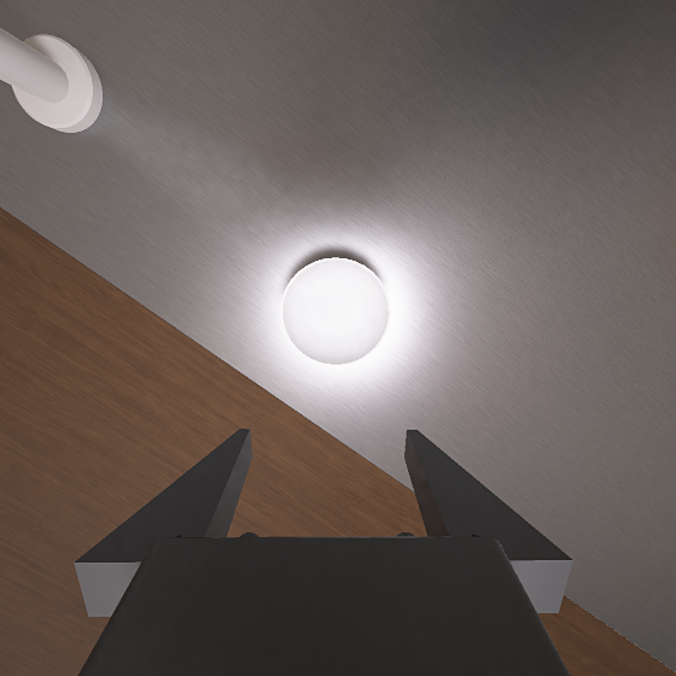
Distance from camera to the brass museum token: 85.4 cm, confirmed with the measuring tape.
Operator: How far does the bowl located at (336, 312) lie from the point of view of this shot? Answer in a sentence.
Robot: The distance from the camera to the bowl located at (336, 312) is 46.9 cm.
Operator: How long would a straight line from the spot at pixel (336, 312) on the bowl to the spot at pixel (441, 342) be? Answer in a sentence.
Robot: The vector from the spot at pixel (336, 312) on the bowl to the spot at pixel (441, 342) has a length of 14.9 cm.
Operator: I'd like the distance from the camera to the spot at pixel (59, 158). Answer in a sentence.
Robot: Along the camera's viewing axis, the spot at pixel (59, 158) is 42.7 cm out.
